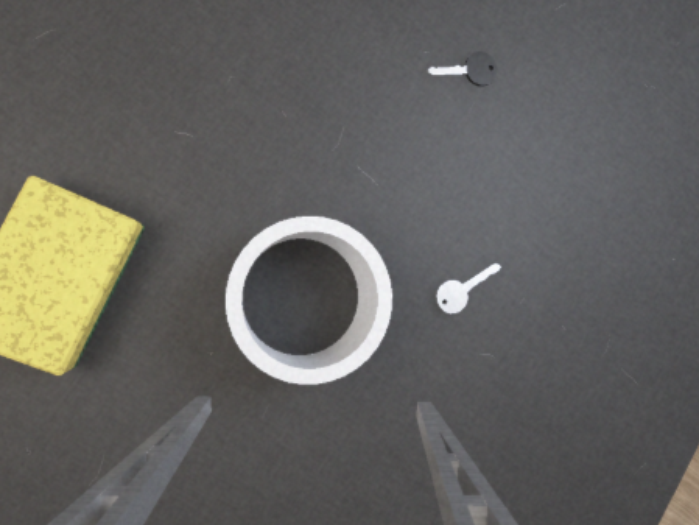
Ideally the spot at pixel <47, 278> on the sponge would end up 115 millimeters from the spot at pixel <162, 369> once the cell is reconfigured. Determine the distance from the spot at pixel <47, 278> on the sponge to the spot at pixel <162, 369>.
82 millimeters
